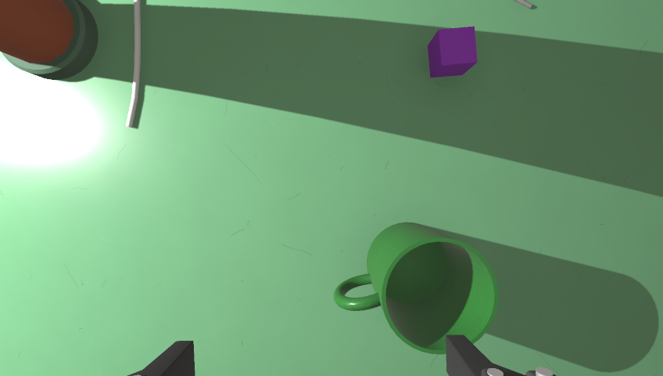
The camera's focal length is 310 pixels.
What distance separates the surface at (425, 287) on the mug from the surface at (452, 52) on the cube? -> 232 millimeters
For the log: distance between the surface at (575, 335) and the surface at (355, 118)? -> 324 millimeters
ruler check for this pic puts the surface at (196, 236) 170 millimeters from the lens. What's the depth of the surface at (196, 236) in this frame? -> 170 millimeters
